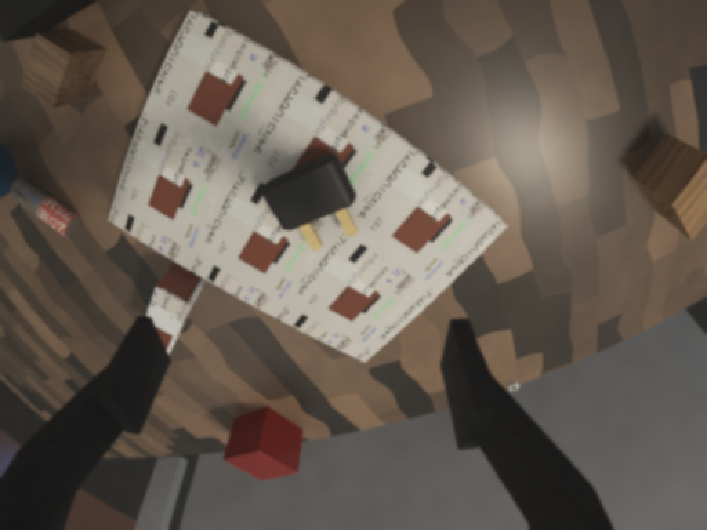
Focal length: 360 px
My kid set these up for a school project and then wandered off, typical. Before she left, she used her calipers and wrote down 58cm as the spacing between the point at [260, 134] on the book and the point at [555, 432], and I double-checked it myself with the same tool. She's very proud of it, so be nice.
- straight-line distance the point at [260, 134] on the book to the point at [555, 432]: 58cm
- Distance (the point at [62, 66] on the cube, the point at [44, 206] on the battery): 12cm
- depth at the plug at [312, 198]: 18cm
